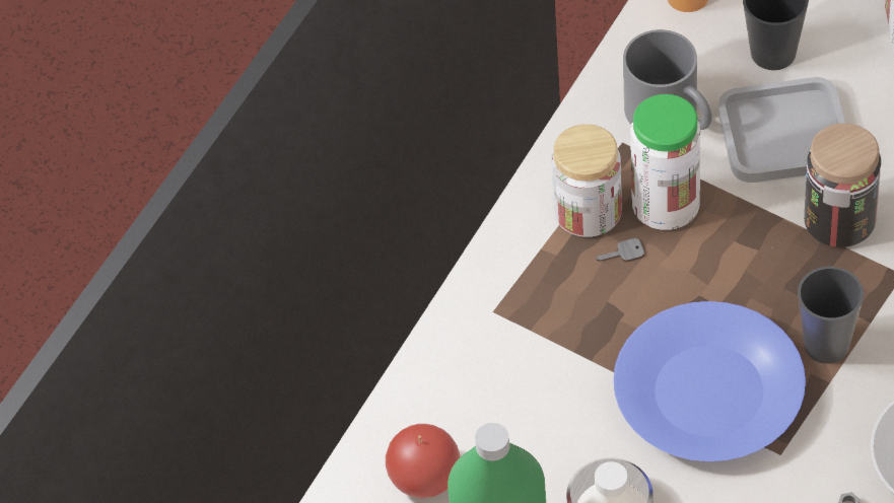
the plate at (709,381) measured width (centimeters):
19
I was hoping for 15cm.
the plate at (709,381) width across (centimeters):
19
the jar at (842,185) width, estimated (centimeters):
7
